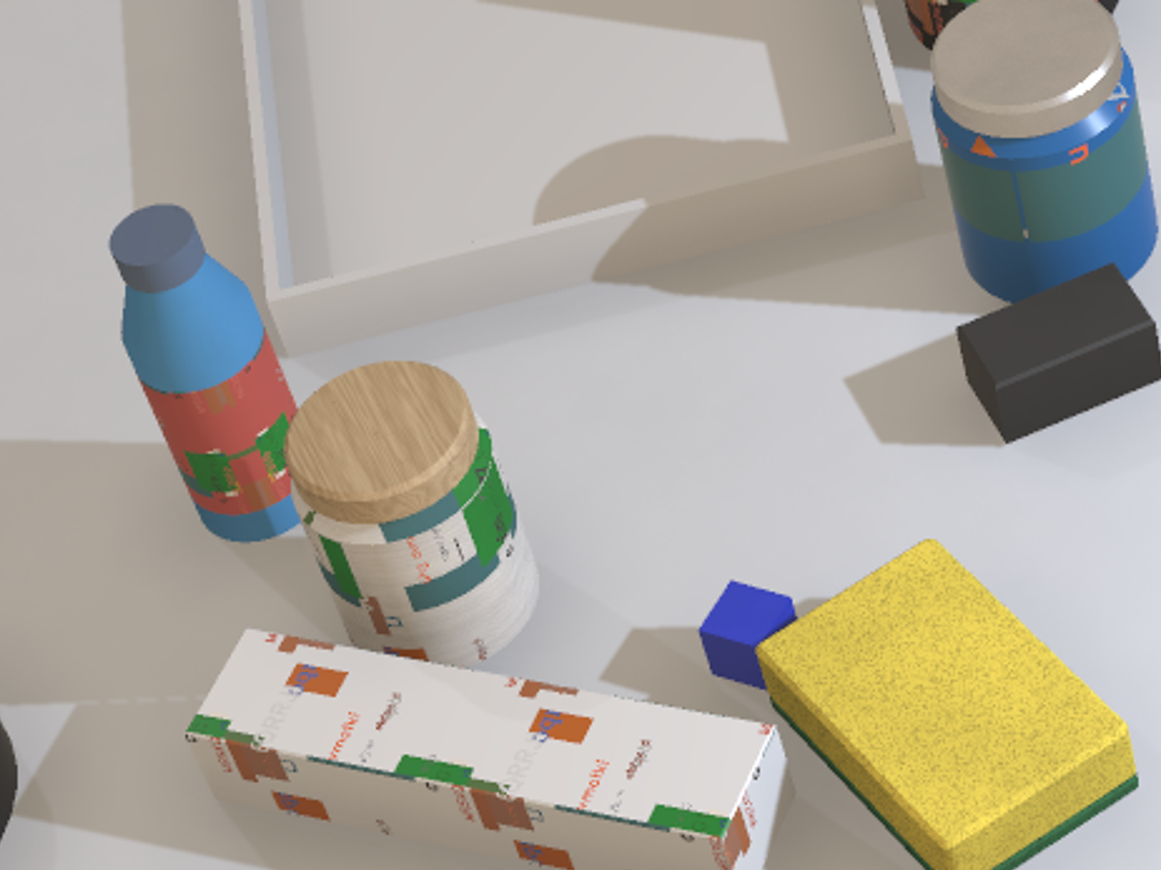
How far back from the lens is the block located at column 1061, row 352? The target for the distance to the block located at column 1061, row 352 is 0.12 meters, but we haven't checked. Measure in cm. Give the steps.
Actual span: about 6.5 cm
Edge pixels: (974, 388), (1150, 315)
Apparent span = sqrt((1150 - 974)^2 + (388 - 315)^2) = 191 px
Focal length: about 3920 px
Distance from the camera = focal length * actual span / apparent span = 3920 * 6.5 / 191 = 133.4 cm
